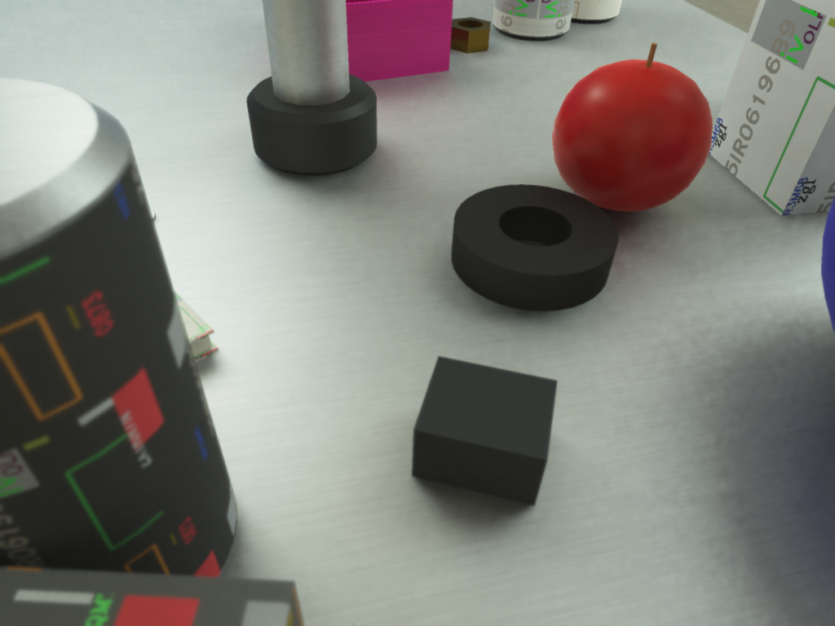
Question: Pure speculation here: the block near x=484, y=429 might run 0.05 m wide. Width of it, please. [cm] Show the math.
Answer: Depth ~ 18.2 cm
Endpoints: (419, 412), (549, 444)
Size in pixels = sqrt((549 - 419)**2 + (444 - 412)**2) = 134 px
Focal length ~ 620 px
Actual size = depth * size in pixels / focal length = 18.2 * 134 / 620 = 3.9 cm
